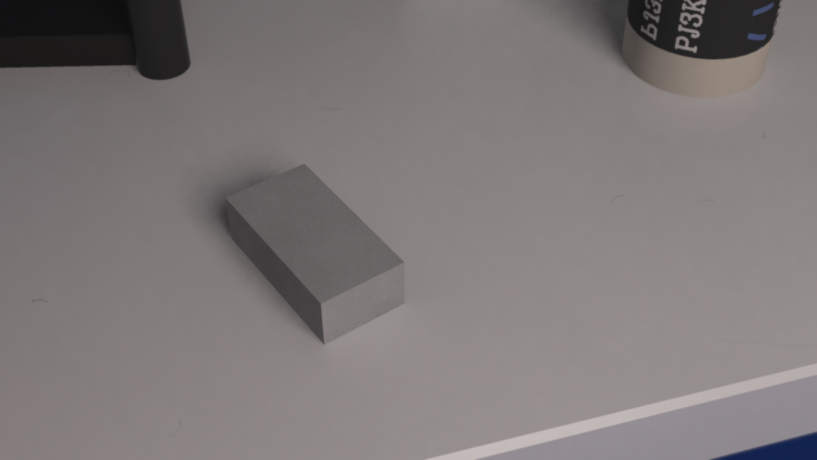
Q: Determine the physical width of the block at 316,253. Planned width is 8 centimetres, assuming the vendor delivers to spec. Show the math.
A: Distance from the camera ~ 30.7 cm
Edges: (274, 286), (355, 215)
Apparent span = sqrt((355 - 274)**2 + (286 - 215)**2) = 108 px
Focal length ~ 1140 px
Real span = distance from the camera * apparent span / focal length = 30.7 * 108 / 1140 = 2.9 cm
